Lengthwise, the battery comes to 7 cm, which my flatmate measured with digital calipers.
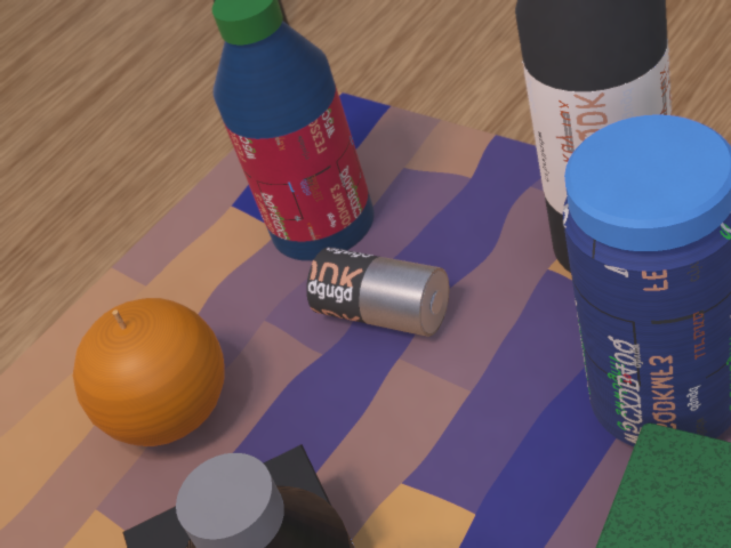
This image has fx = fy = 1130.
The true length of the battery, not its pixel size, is 7 cm.
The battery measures 3 cm across.
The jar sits 40 cm from the camera.
